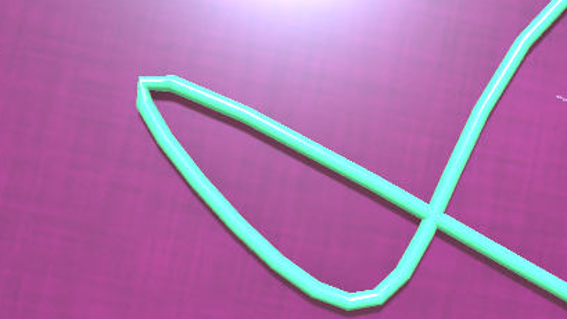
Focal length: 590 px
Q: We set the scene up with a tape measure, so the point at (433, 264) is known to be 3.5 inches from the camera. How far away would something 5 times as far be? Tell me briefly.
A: That comes to 17.5 inches.
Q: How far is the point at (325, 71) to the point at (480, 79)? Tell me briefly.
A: It comes to 1 inch.
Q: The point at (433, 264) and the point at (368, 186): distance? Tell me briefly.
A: I get 0.6 inches.
